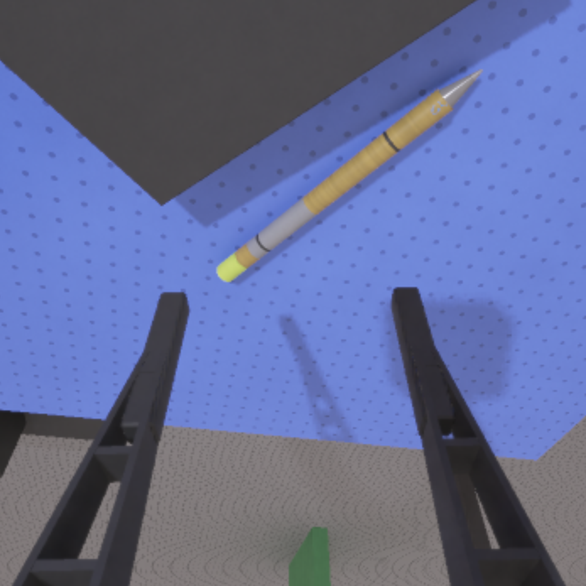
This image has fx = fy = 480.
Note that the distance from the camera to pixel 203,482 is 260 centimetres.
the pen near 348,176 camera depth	17.9 centimetres
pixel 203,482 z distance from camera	260 centimetres
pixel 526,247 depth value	21.8 centimetres
